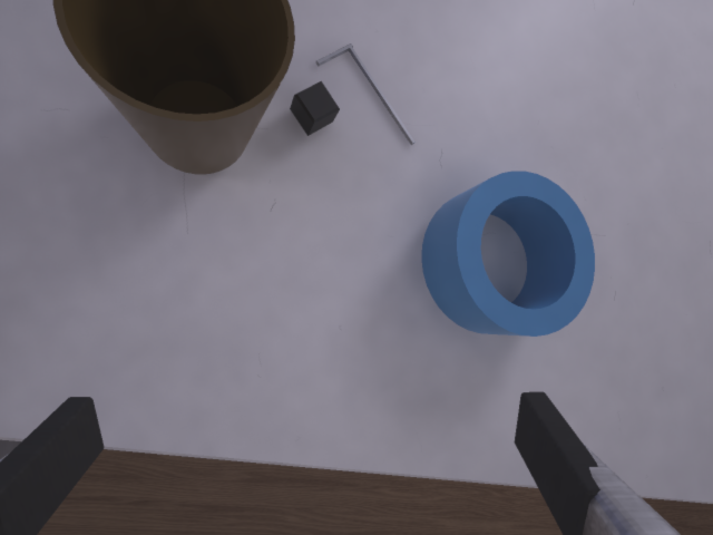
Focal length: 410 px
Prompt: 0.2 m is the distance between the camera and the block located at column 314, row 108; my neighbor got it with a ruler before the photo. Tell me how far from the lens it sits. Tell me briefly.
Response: Depth: 0.2 m.

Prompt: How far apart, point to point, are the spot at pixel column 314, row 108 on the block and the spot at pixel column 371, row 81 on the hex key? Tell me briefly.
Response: Straight line: 0.047 m.

